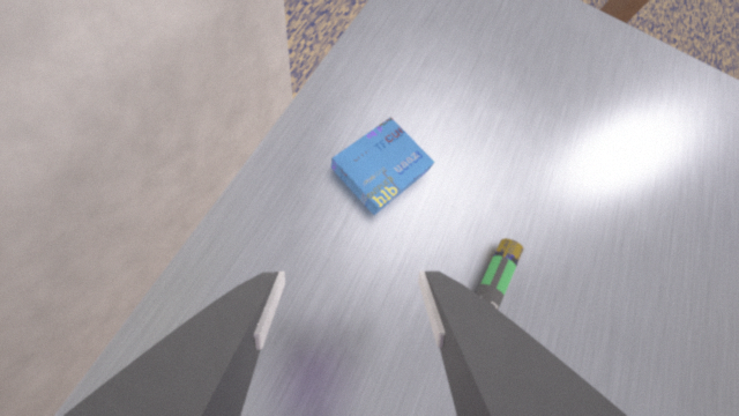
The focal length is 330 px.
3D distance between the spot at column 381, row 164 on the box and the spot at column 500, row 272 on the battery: 14 centimetres
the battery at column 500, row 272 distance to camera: 28 centimetres
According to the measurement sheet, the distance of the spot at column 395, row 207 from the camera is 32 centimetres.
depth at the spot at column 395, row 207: 32 centimetres
